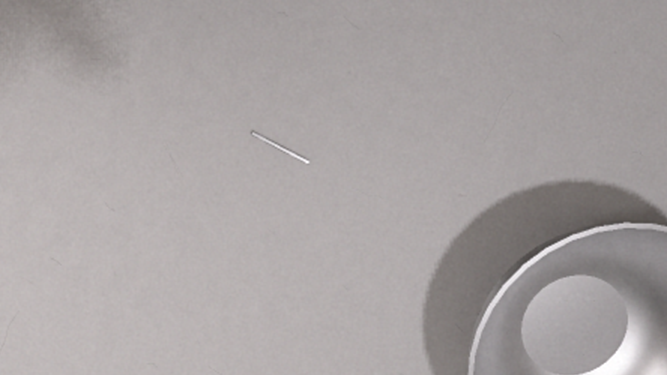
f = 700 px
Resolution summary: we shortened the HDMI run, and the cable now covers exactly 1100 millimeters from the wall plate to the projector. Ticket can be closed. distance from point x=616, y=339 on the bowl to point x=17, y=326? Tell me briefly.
As the crow flies, point x=616, y=339 on the bowl to point x=17, y=326 is 394 millimeters.

